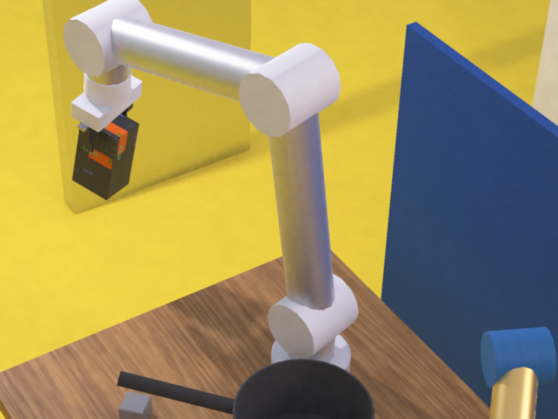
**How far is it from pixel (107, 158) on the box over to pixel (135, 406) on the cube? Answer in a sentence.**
In the real scene, pixel (107, 158) on the box and pixel (135, 406) on the cube are separated by 0.43 m, point to point.

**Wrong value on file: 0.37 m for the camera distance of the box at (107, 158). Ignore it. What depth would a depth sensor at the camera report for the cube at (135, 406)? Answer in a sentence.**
The distance from the camera to the cube at (135, 406) is 1.92 m.

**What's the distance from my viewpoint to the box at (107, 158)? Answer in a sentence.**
In camera coordinates, the box at (107, 158) has a depth of 2.13 m.

